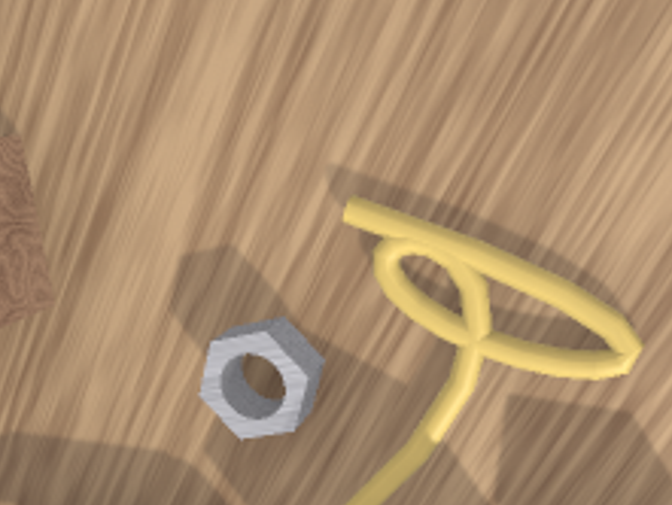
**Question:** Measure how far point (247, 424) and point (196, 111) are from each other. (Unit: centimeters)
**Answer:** 7.6

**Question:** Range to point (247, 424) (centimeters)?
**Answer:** 20.7

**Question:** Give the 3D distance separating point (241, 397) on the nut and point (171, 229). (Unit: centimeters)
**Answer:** 4.6

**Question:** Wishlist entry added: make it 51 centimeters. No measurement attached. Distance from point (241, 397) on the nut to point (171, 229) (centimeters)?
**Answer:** 4.6

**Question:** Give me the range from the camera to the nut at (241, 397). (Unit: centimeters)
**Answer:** 21.4

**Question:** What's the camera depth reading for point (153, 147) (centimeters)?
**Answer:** 21.5

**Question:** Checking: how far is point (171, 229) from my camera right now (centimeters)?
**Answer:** 21.8

